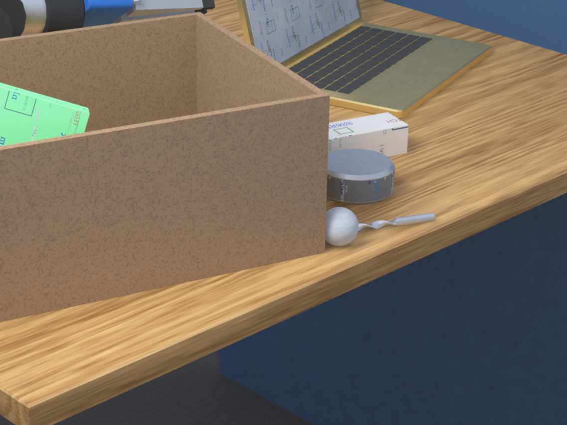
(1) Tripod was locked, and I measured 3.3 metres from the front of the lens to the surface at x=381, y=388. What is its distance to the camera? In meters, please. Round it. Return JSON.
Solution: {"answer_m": 3.3}
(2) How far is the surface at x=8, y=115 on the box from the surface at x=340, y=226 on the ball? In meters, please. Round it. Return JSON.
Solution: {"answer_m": 0.4}
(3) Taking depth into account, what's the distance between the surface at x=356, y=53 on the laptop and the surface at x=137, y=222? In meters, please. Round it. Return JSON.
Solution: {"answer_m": 0.9}
